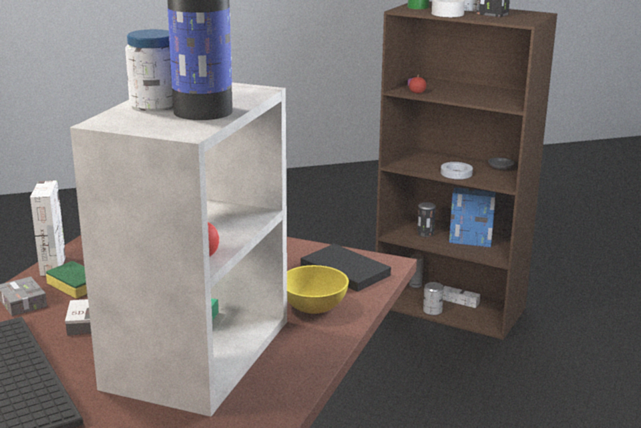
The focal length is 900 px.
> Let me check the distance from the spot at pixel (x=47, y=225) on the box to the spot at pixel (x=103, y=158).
Approximately 0.56 m
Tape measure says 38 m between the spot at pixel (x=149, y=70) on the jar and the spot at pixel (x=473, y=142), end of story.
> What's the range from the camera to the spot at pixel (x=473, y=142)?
Approximately 3.44 m
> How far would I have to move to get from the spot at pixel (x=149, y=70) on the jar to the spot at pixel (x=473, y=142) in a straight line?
About 2.28 m, going by the photo. Is 38 m a typo?
